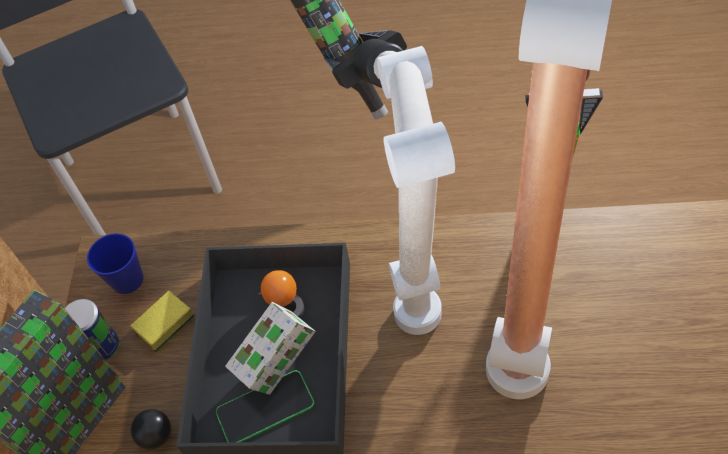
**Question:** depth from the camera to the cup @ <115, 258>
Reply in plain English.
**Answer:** The depth of the cup @ <115, 258> is 1.64 m.

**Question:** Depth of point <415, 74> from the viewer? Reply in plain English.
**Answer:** The camera is separated from point <415, 74> by 1.24 m.

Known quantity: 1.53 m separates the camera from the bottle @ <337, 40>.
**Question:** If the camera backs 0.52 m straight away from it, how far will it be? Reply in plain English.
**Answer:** It works out to 2.05 m.

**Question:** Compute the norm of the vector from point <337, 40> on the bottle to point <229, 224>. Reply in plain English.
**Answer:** Going straight from point <337, 40> on the bottle to point <229, 224> covers 1.19 m.

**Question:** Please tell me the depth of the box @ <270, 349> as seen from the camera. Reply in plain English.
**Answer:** The range from the camera to the box @ <270, 349> is 1.41 m.

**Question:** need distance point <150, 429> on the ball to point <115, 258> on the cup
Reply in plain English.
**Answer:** The Euclidean distance from point <150, 429> on the ball to point <115, 258> on the cup measures 0.38 m.

